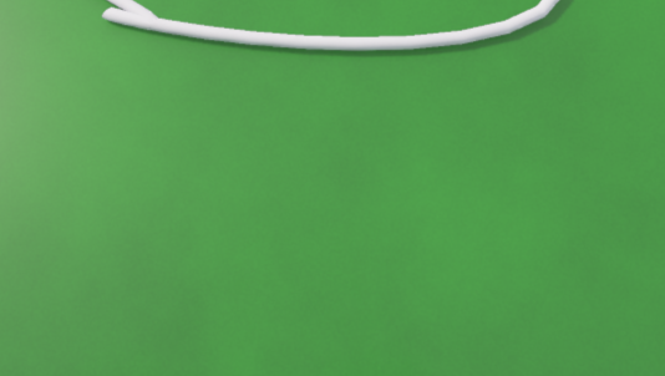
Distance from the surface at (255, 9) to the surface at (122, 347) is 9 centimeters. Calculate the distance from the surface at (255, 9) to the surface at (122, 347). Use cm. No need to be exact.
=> 9 centimeters.
